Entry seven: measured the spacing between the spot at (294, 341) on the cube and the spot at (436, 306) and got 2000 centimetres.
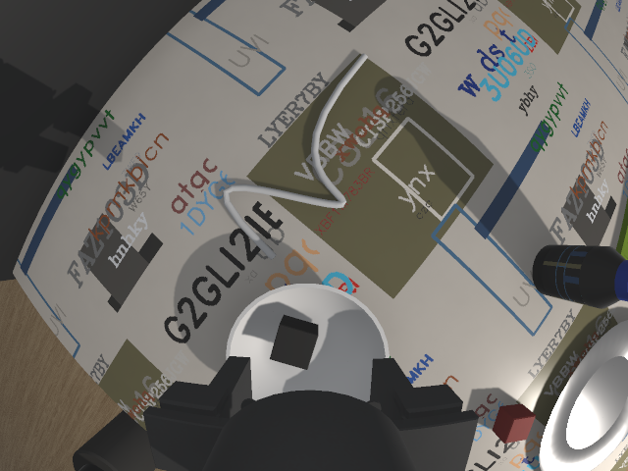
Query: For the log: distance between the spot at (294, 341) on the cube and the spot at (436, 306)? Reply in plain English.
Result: 2000 centimetres can't be right. It looks like about 12.2 centimetres.
